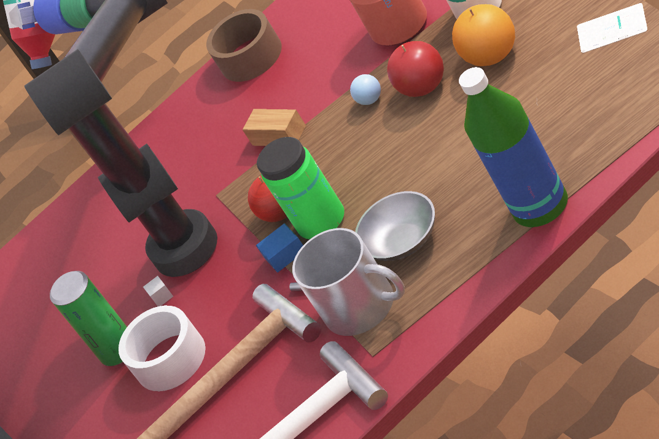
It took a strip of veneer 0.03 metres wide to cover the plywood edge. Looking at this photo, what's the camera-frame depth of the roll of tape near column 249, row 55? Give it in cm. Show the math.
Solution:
True size ≈ 9.1 cm
Edge pixels: (216, 62), (272, 27)
Apparent size = sqrt((272 - 216)^2 + (62 - 27)^2) = 66 px
Focal length ≈ 2060 px
Distance from the camera = focal length * true size / apparent size = 2060 * 9.1 / 66 = 284.0 cm
